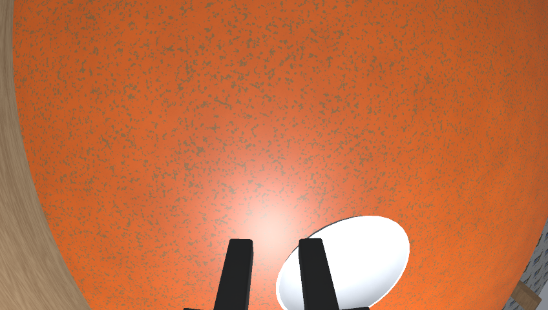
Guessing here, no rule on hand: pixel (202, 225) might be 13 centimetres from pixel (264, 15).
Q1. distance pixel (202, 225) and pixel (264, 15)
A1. 18.1 centimetres.

